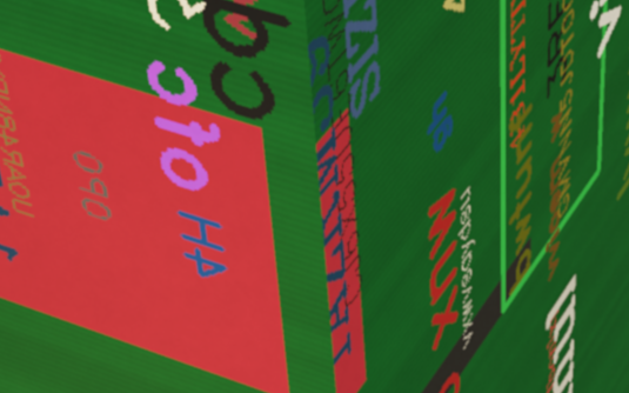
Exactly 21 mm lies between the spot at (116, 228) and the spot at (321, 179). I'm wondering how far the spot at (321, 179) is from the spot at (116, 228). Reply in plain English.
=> As the crow flies, the spot at (116, 228) to the spot at (321, 179) is 21 mm.
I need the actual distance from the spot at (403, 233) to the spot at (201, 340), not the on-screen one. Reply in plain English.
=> Measured point to point, the spot at (403, 233) and the spot at (201, 340) are 17 mm apart.
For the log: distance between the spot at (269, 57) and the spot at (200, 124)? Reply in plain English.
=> Straight-line distance, the spot at (269, 57) to the spot at (200, 124): 10 mm.
